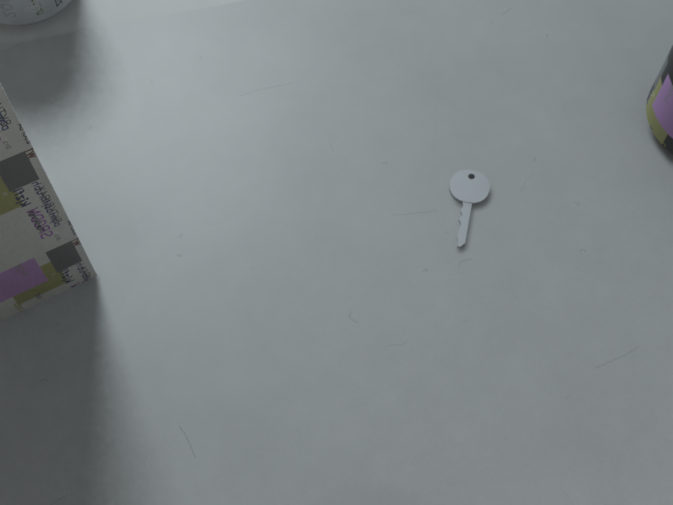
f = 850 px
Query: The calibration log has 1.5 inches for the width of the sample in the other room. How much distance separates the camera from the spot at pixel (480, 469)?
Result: roughly 16.6 inches
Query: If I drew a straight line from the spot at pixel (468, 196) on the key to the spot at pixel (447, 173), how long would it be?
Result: roughly 0.8 inches
